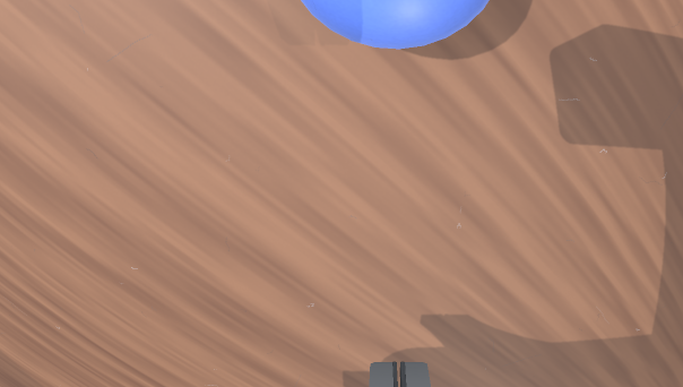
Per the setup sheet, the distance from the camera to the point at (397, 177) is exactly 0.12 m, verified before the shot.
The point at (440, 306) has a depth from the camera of 0.14 m.
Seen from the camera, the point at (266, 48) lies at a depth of 0.1 m.
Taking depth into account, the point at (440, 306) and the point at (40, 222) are 0.14 m apart.
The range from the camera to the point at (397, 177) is 0.12 m.
